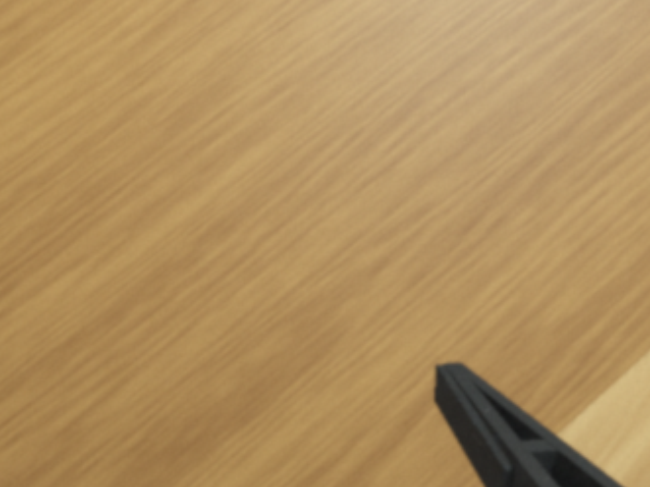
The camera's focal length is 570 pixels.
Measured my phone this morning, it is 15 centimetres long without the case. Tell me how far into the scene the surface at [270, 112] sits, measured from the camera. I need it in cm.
16.6 centimetres
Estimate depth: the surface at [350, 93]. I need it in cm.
16.8 centimetres
